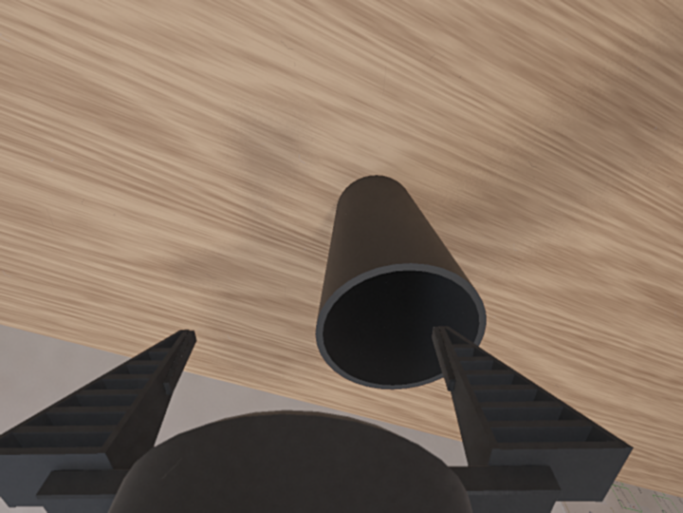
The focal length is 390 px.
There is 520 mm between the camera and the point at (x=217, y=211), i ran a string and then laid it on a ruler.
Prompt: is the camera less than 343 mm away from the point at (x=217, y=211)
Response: Nope

